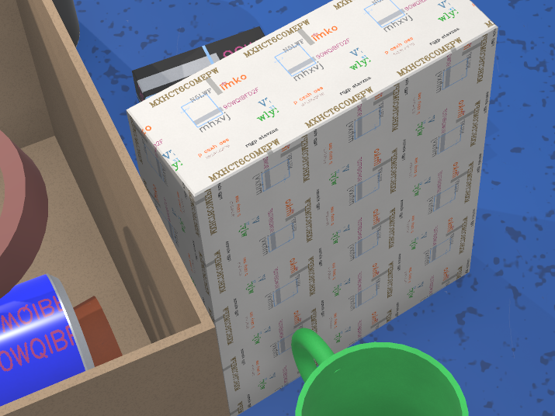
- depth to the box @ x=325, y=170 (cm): 65.6
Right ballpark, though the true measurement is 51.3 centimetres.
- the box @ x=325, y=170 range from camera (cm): 51.3
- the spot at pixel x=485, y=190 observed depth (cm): 67.5
